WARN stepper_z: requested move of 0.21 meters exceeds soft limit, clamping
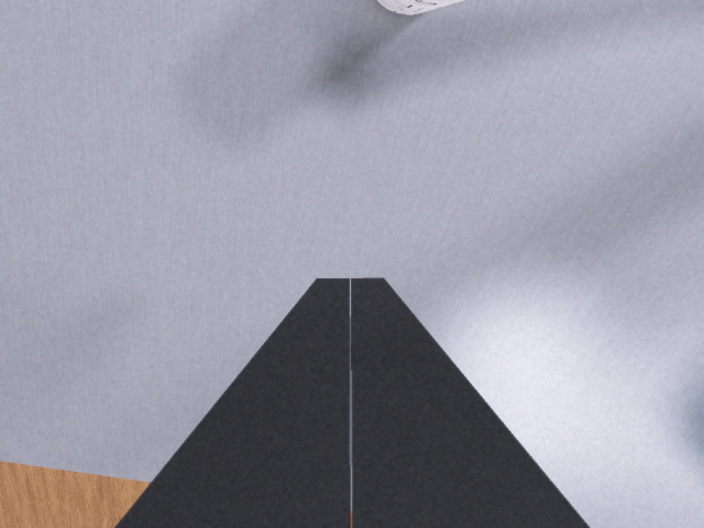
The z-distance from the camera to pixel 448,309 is 0.326 meters.
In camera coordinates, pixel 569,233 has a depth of 0.295 meters.
